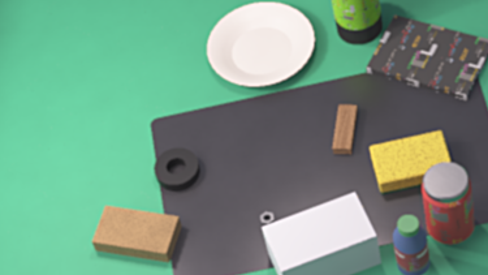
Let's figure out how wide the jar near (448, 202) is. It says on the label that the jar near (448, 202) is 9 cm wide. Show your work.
True span = 9.0 cm, as given
Answer: 9.0 cm
